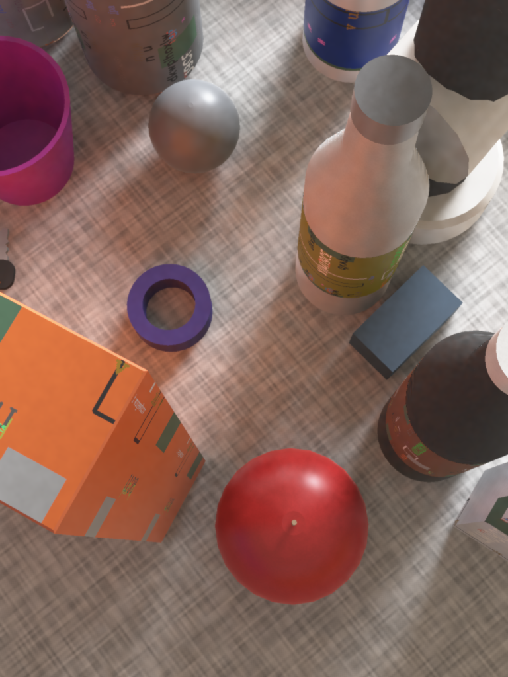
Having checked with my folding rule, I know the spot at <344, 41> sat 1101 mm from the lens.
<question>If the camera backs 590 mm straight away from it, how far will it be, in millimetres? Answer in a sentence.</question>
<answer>That comes to 1691 mm.</answer>
